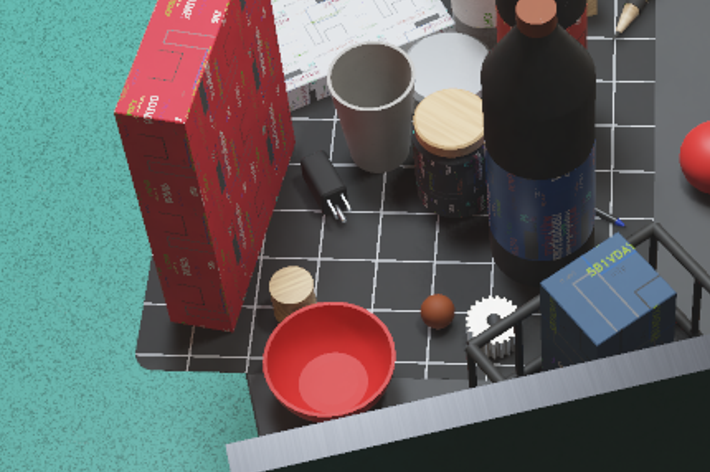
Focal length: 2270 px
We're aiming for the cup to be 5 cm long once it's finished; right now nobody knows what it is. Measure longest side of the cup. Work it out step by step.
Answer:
Depth ≈ 194.0 cm
Opposite edges: (371, 42), (371, 170)
Apparent size = 170 - 42 = 128 px
True size = depth × apparent size / focal length = 194.0 × 128 / 2270 = 10.9 cm
